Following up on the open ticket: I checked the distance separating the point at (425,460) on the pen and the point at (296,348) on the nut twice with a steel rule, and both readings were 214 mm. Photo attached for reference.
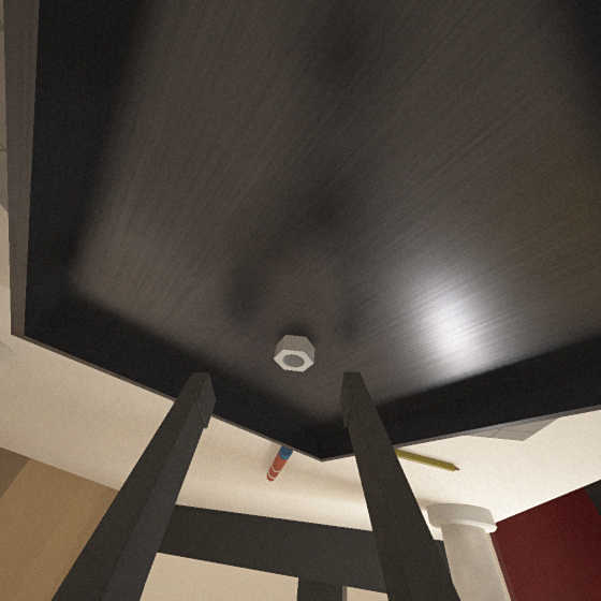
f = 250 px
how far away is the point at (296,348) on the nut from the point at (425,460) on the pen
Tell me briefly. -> 214 mm, going by the figure you gave.
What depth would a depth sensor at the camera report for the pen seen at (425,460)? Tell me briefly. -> The camera is 243 mm from the pen seen at (425,460).
